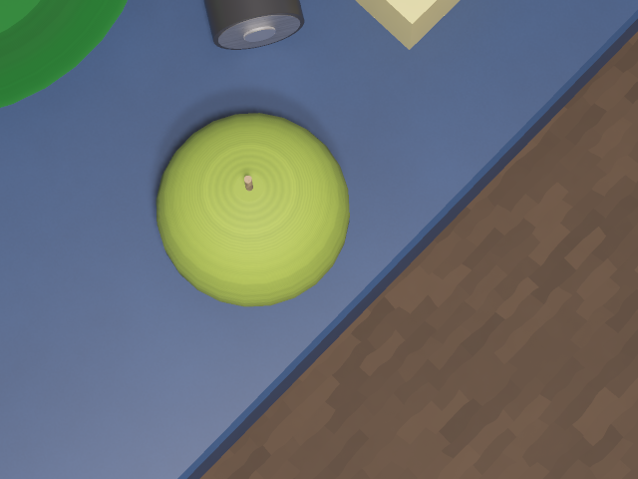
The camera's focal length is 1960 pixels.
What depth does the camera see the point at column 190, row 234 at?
25.1 inches

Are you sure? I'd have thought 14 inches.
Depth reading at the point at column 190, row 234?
25.1 inches

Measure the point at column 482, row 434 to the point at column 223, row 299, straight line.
37.2 inches

